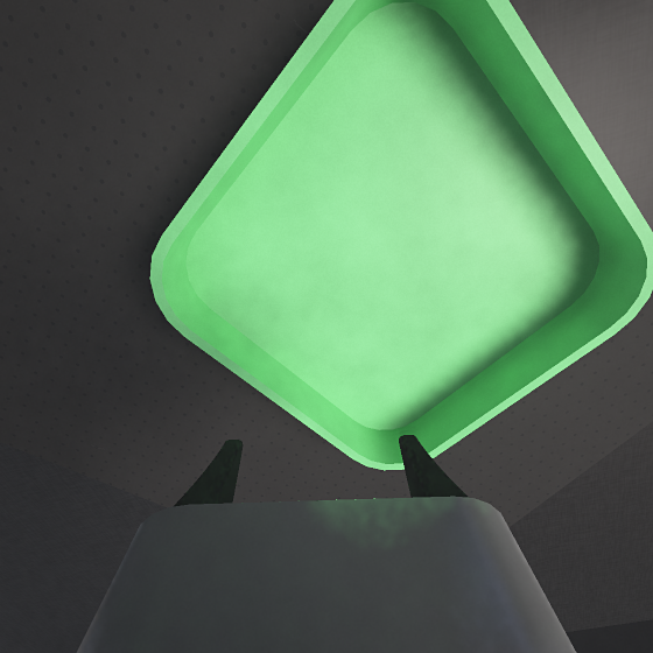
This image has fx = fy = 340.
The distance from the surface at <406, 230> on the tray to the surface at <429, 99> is 64 millimetres.
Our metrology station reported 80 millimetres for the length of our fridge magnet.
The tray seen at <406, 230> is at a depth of 196 millimetres.
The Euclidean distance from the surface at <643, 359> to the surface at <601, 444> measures 79 millimetres.
